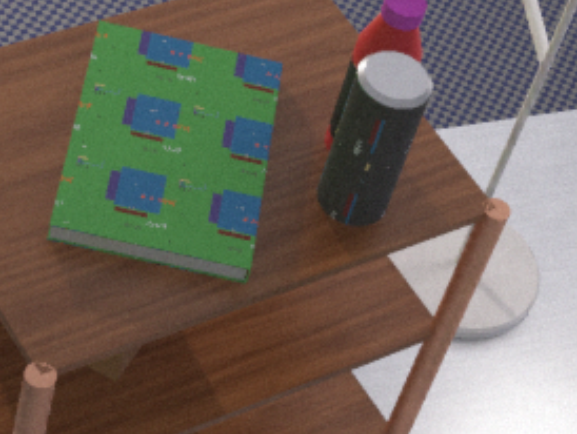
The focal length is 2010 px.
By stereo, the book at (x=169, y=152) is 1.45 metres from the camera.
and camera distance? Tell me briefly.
1.45 metres, going by the figure you gave.
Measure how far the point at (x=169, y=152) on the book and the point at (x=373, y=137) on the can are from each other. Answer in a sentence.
I get 0.16 metres.
